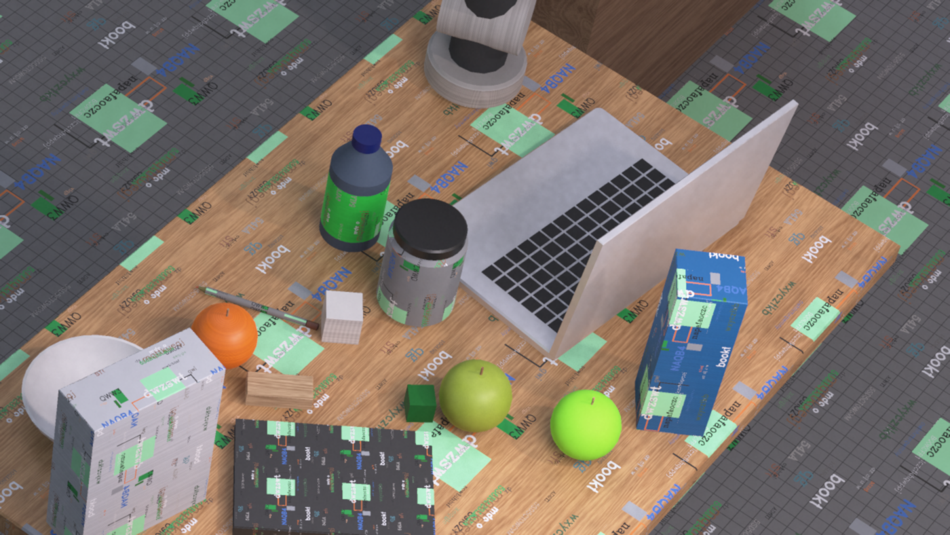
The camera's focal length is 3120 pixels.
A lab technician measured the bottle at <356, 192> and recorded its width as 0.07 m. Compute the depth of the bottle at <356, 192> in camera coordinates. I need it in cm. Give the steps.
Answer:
Real span = 7.0 cm (as stated)
Opposite edges: (327, 182), (388, 193)
Span in pixels = √((388 − 327)² + (193 − 182)²) = 62 px
Distance from the camera = focal length × real span / span in pixels = 3120 × 7.0 / 62 = 352.3 cm
